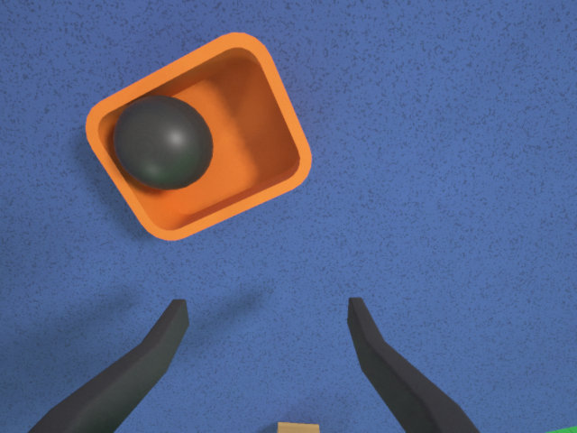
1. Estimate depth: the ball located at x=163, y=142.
4.9 in
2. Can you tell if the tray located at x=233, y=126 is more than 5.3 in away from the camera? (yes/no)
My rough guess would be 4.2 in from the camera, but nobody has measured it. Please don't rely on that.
yes
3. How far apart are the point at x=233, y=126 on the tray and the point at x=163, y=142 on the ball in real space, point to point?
2 in
